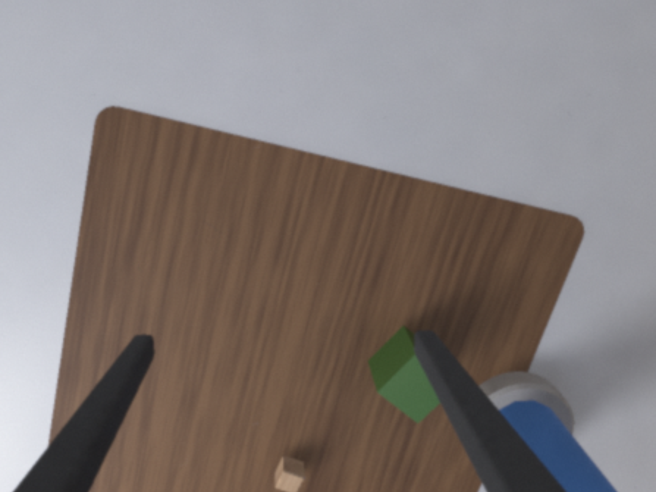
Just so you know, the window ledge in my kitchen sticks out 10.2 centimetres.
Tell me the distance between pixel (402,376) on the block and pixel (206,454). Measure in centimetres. 19.7 centimetres
